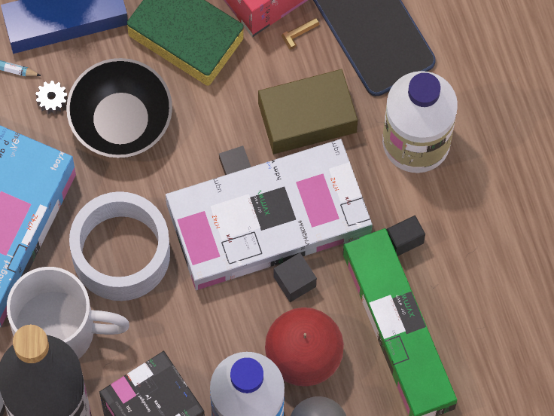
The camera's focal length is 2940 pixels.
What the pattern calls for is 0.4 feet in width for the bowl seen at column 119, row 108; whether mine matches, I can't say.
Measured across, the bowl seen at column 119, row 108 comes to 0.3 feet.
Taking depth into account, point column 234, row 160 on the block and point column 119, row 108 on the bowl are 0.4 feet apart.
